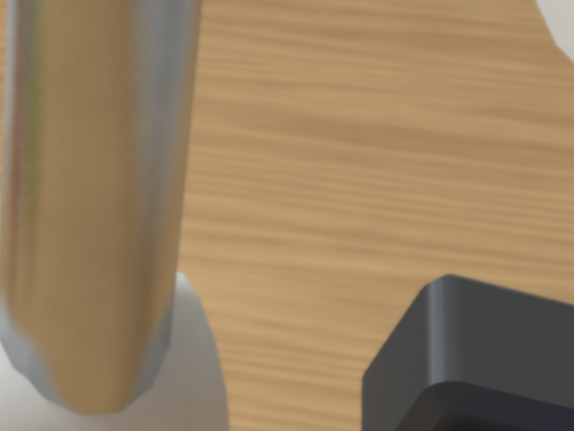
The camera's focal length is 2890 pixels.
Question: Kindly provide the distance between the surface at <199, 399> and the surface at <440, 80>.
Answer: about 0.442 m

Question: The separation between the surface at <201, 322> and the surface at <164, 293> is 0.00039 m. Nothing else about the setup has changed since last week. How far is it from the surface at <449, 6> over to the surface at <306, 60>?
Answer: about 0.082 m

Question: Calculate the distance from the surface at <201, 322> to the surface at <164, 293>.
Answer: It looks closer to 0.035 m, so I'd double-check that 0.00039 m.

